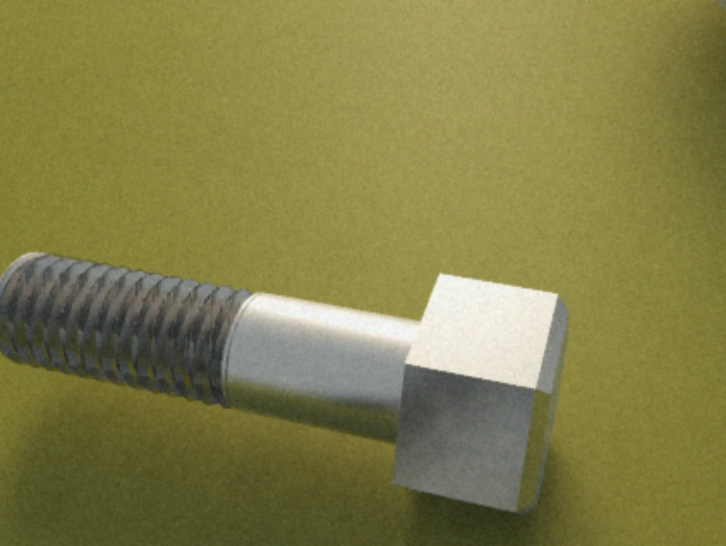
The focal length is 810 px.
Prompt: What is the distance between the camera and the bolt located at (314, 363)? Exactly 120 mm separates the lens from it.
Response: 120 mm.

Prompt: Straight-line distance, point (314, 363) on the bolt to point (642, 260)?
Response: 80 mm.

